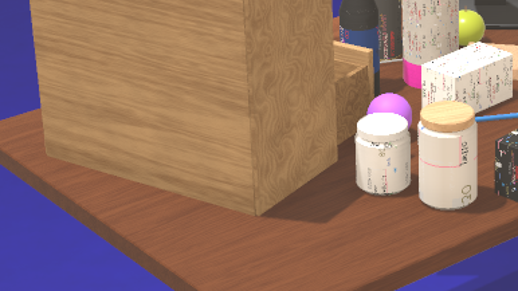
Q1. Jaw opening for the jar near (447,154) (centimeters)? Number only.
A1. 8

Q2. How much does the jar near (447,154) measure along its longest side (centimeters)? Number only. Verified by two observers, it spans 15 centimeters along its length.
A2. 15

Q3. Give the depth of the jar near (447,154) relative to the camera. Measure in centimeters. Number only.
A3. 225

